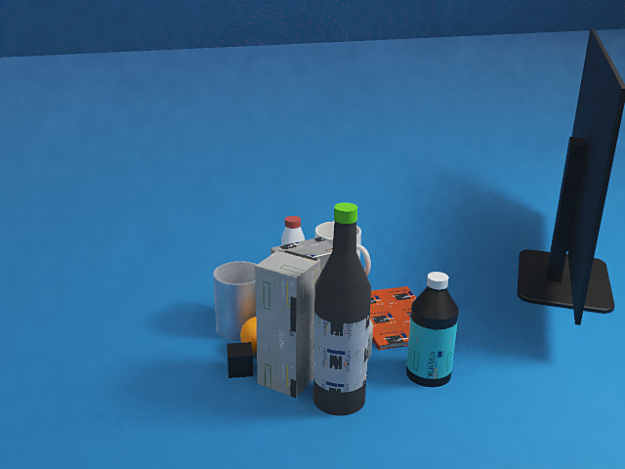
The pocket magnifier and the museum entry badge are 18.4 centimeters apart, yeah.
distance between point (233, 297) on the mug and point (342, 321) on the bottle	26 centimeters
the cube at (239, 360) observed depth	105 centimeters
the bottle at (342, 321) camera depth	92.1 centimeters
